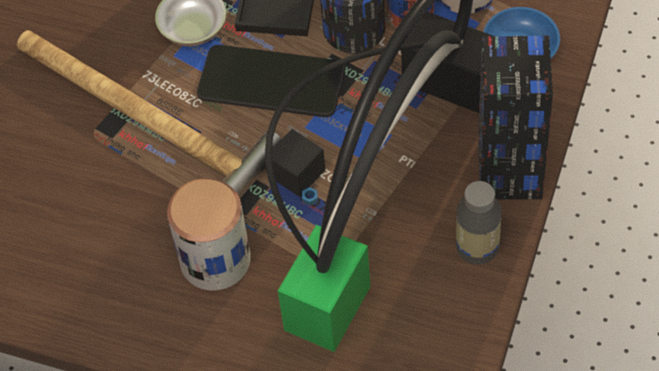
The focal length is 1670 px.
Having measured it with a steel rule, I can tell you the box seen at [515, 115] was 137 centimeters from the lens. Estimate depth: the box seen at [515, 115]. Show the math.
Depth = 137.0 cm (from the question)
Answer: 137.0 cm
